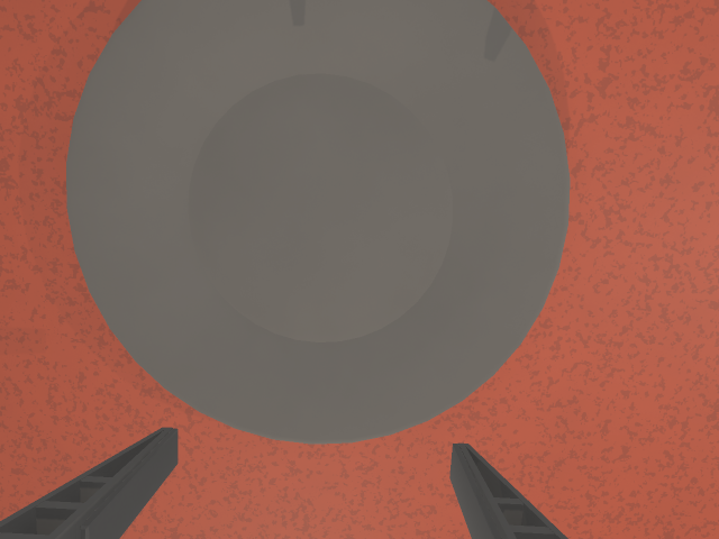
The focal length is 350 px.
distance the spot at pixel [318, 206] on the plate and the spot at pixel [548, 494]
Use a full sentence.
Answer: The straight-line distance between the spot at pixel [318, 206] on the plate and the spot at pixel [548, 494] is 24.4 cm.
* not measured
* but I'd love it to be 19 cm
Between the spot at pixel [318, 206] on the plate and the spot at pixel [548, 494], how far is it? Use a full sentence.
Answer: The direct distance between the spot at pixel [318, 206] on the plate and the spot at pixel [548, 494] works out to 24.4 cm.
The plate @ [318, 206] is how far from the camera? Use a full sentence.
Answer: Relative to the camera, the plate @ [318, 206] sits at a depth of 20.3 cm.
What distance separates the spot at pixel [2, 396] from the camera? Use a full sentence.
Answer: The depth of the spot at pixel [2, 396] is 22.9 cm.
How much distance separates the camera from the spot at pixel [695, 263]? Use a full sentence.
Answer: Along the camera's viewing axis, the spot at pixel [695, 263] is 20.8 cm out.
